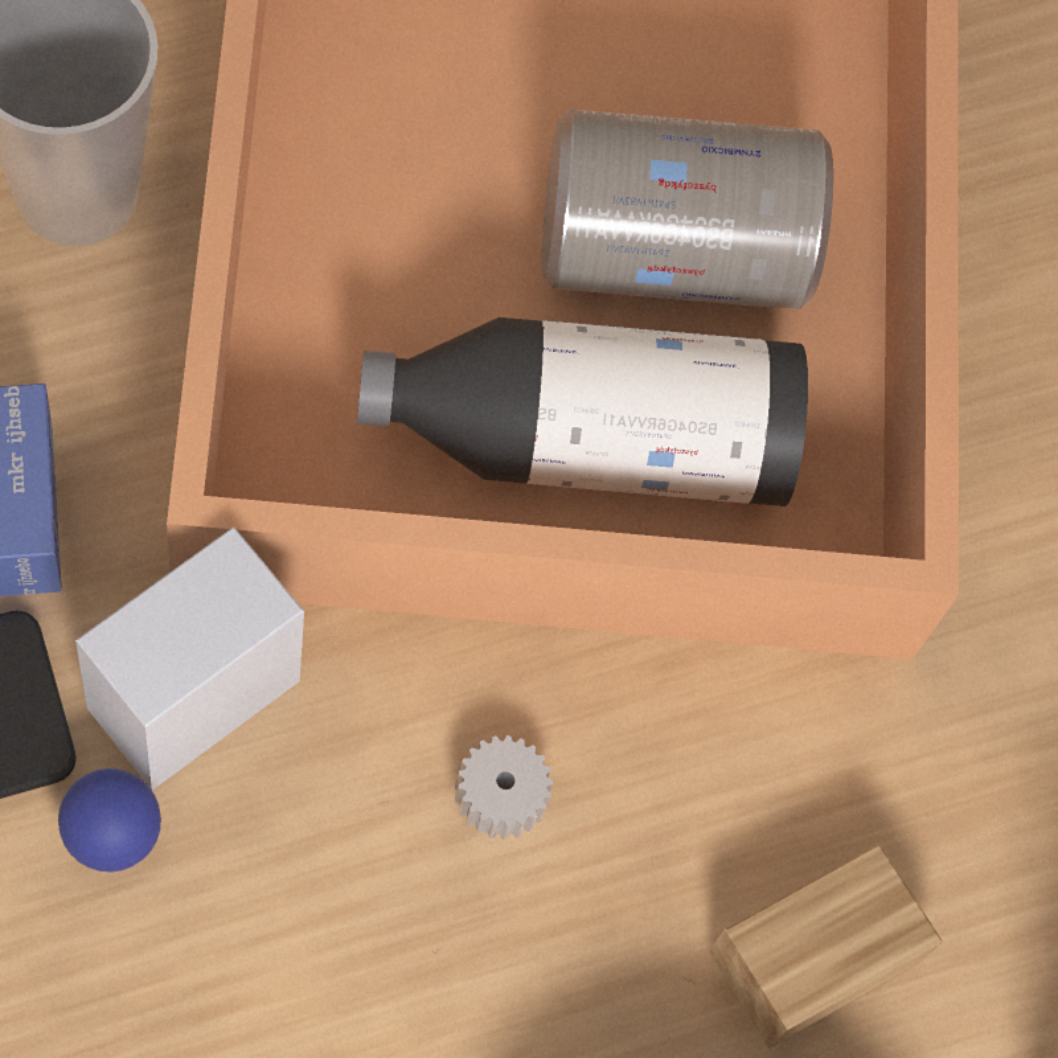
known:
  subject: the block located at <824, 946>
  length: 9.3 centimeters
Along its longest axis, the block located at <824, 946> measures 9.3 centimeters.
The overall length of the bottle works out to 21.5 centimeters.
